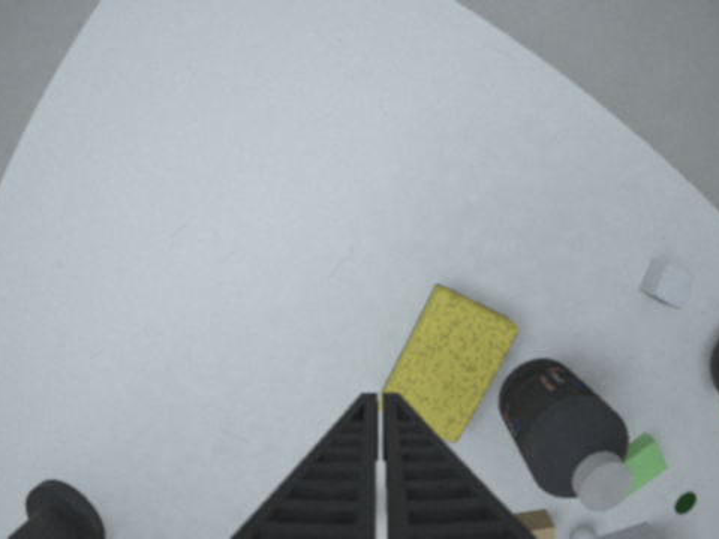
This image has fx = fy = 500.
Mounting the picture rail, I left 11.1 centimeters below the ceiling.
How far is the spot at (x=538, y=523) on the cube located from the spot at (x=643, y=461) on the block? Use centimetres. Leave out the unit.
9.8
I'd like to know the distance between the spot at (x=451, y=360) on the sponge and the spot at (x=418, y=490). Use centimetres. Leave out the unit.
23.8
